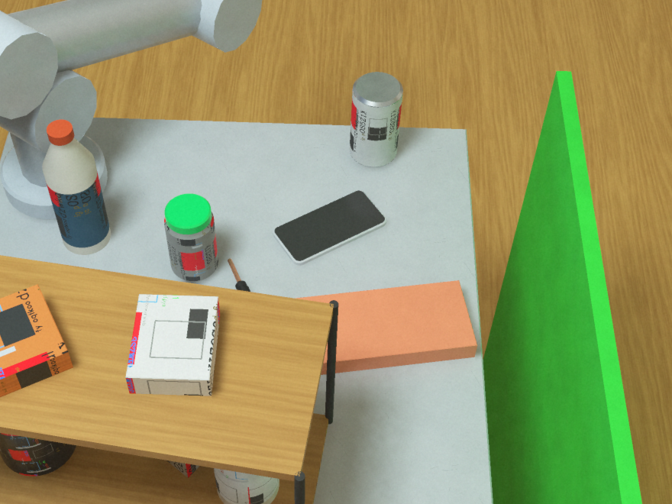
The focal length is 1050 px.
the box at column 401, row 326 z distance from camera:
1263 mm
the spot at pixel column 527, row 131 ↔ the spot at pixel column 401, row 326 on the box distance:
1316 mm
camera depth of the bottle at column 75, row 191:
1257 mm
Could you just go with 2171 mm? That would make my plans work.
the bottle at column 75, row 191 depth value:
1257 mm
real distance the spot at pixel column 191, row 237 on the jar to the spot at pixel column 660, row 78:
1696 mm
